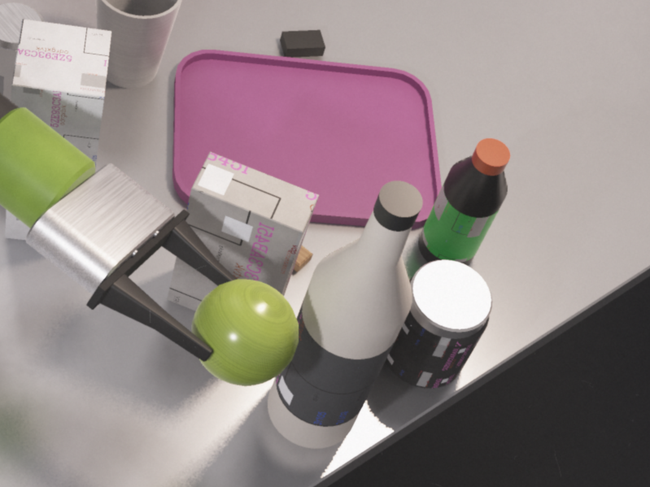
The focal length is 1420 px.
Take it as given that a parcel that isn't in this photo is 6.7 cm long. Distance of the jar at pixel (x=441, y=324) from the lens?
114.7 cm

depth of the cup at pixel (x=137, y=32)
126.8 cm

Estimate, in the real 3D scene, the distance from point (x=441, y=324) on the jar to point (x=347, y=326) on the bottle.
15 cm

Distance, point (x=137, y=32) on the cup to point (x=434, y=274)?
34.9 cm

